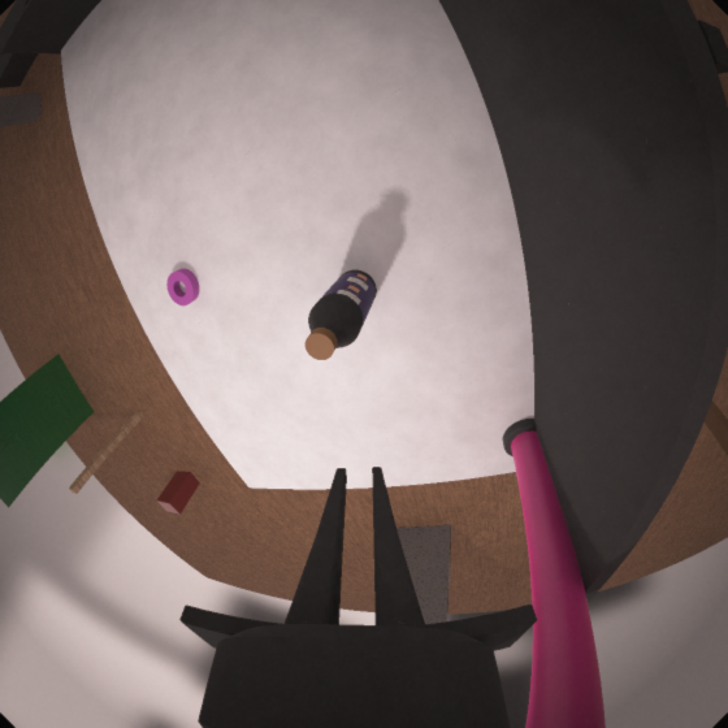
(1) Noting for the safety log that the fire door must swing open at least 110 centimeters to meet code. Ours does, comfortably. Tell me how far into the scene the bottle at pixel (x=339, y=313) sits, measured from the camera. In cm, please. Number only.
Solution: 32.3
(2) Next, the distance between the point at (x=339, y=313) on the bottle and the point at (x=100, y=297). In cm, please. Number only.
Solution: 189.7
